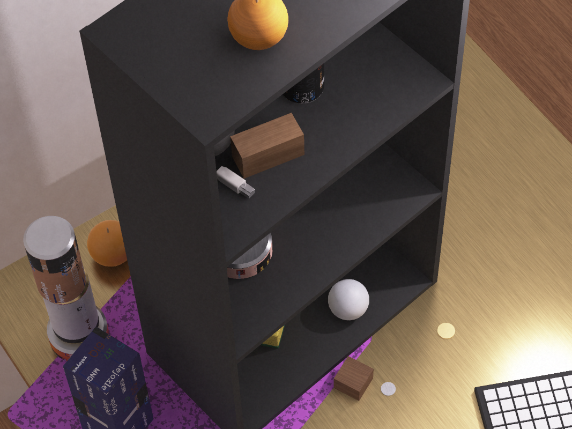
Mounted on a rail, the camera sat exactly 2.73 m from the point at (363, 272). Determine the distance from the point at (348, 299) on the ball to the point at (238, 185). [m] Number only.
0.55
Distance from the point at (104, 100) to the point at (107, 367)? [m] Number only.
0.52
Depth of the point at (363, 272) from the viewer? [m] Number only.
2.73
